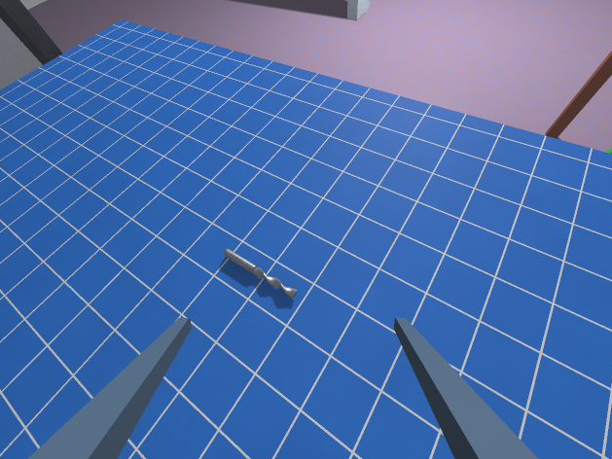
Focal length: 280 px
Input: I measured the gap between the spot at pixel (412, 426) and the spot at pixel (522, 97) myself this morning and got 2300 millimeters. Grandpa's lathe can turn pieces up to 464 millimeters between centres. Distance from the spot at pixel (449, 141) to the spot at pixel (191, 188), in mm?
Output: About 336 millimeters.
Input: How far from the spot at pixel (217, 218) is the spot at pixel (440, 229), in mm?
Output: About 250 millimeters.
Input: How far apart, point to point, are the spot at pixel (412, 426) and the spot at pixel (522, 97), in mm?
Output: 2300 millimeters.
